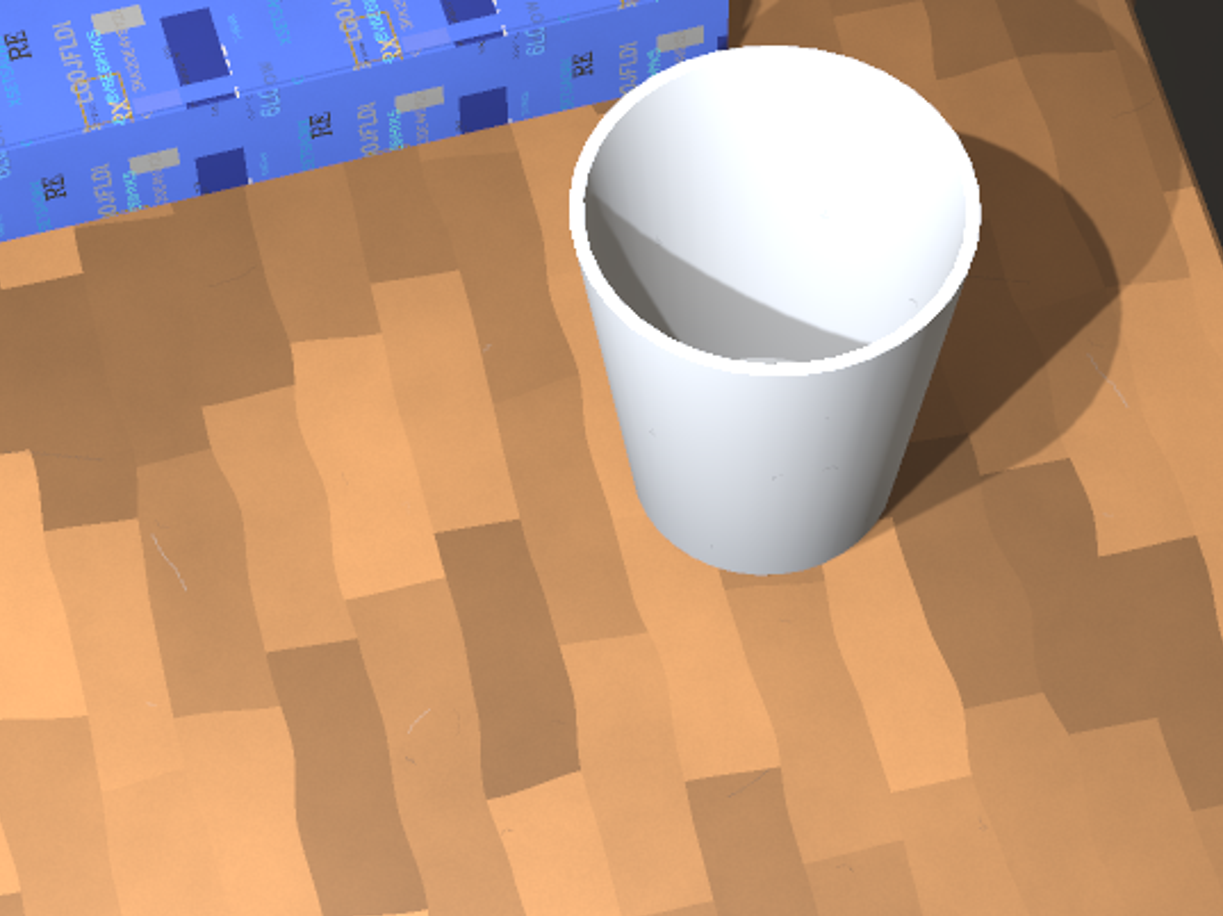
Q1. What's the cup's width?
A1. approximately 8.2 centimeters

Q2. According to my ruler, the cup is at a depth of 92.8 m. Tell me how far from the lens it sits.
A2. I think there's been a mix-up: it looks like 92.8 centimeters, not 92.8 m.

